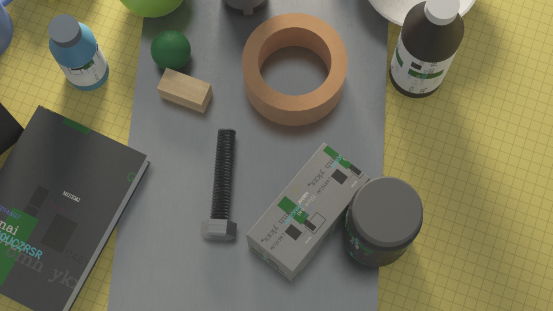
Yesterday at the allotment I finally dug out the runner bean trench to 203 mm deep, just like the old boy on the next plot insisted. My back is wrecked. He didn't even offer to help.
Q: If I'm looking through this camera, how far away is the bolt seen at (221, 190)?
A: 885 mm
